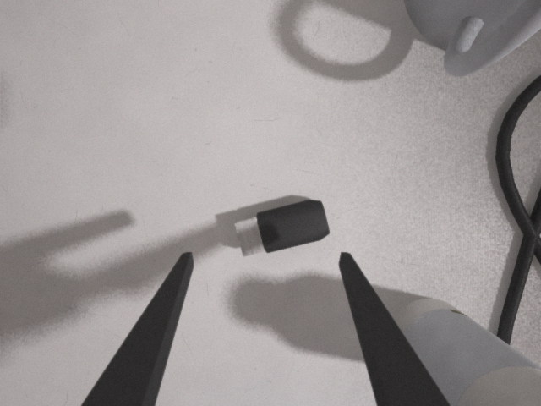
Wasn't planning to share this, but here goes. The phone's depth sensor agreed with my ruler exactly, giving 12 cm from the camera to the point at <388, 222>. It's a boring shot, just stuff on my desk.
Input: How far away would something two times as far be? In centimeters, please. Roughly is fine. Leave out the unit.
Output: 24
